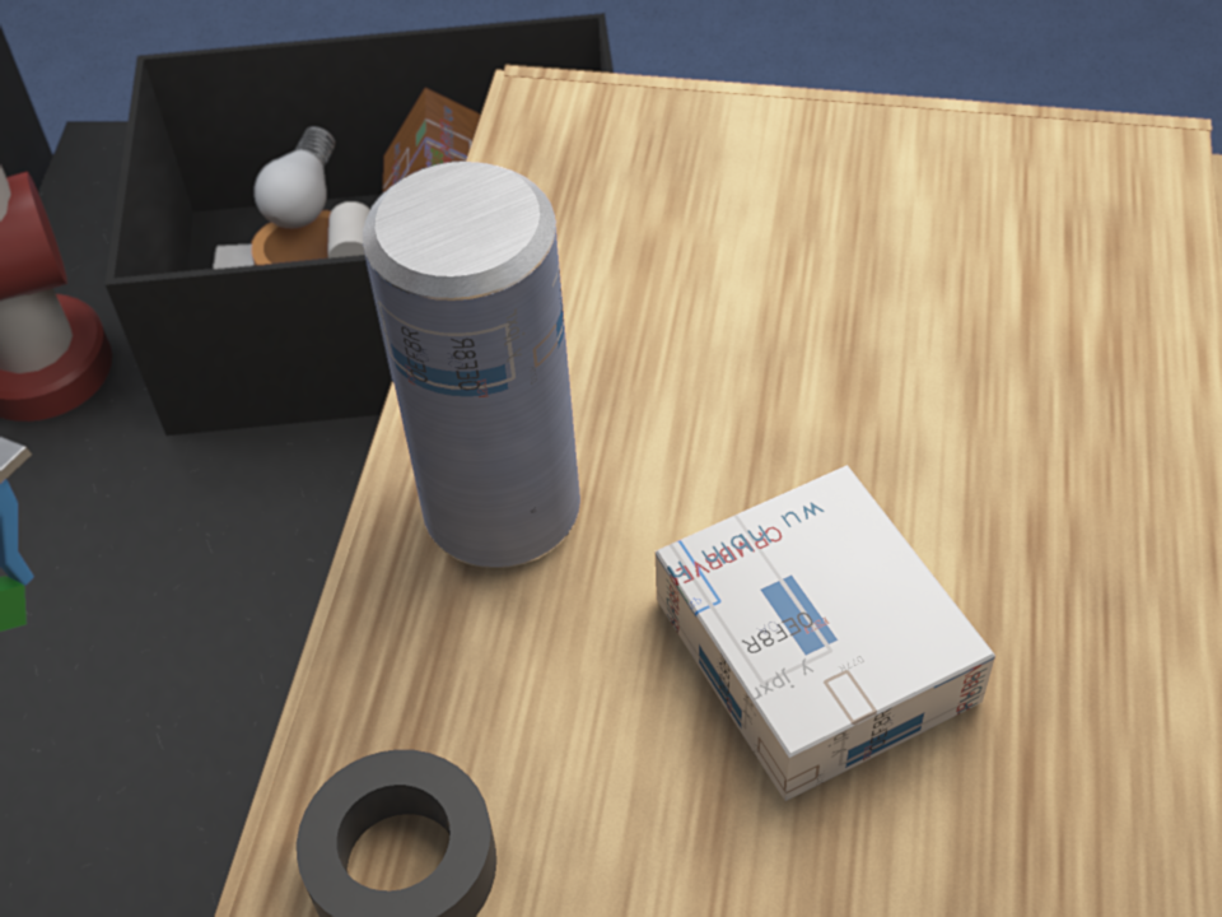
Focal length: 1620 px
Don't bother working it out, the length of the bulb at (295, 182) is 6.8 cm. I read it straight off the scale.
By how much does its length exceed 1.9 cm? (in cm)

It works out to 4.9 cm.

